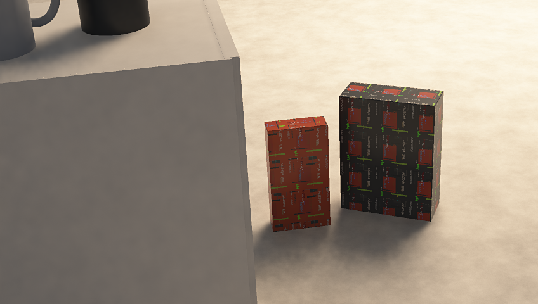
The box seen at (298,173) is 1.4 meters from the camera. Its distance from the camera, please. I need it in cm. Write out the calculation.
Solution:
Distance ≈ 140.0 cm (from the question)
There's nothing to calculate: the depth is 140.0 cm.
